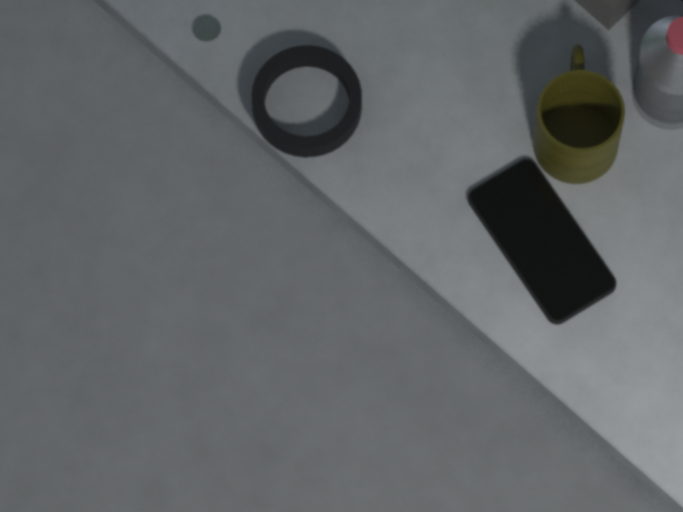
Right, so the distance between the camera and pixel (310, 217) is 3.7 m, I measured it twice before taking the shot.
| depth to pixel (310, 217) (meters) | 3.7 |
